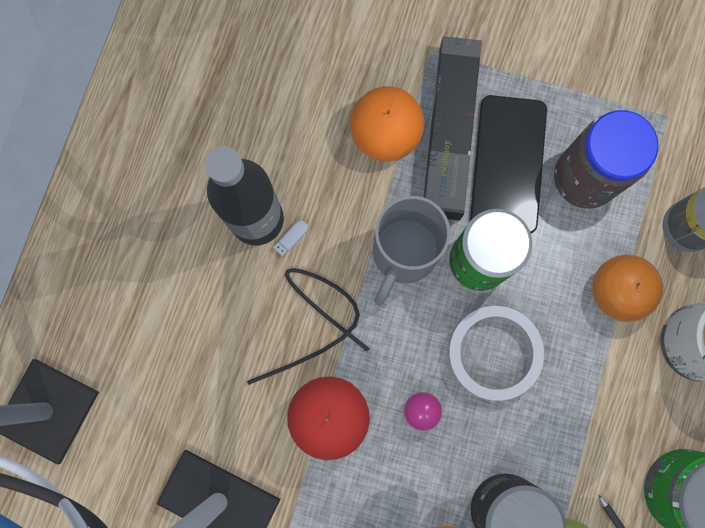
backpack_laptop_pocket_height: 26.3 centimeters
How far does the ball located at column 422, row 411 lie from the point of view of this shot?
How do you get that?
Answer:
Real span ≈ 3.9 cm
Opposite edges: (403, 411), (442, 411)
Span in the image = 442 − 403 = 39 px
Focal length ≈ 830 px
Depth = focal length × real span / span in the image = 830 × 3.9 / 39 = 83.0 cm
